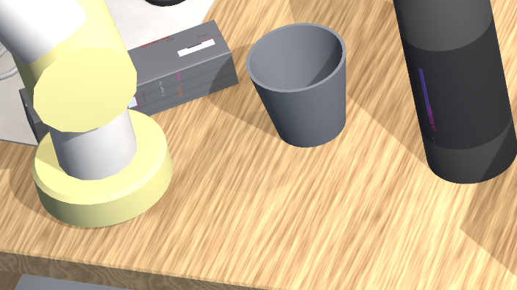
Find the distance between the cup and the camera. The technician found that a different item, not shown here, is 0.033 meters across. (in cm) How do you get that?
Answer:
True size ≈ 7.7 cm
Edge pixels: (254, 85), (346, 85)
Size in the image = 346 − 254 = 92 px
Focal length ≈ 4090 px
Depth = focal length × true size ÷ size in the image = 4090 × 7.7 ÷ 92 = 342.3 cm
